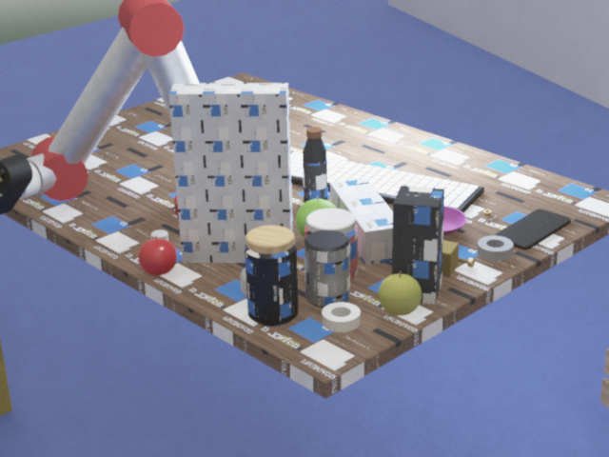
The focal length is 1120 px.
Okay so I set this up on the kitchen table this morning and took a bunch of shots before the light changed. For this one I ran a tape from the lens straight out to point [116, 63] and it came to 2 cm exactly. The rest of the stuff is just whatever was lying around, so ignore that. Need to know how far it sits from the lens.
Roughly 2 metres. The 2 cm figure must have the wrong number or unit.
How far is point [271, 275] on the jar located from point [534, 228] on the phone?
Around 0.57 metres.
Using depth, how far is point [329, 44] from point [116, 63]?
Around 4.38 metres.
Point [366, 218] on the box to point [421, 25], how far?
Around 4.79 metres.
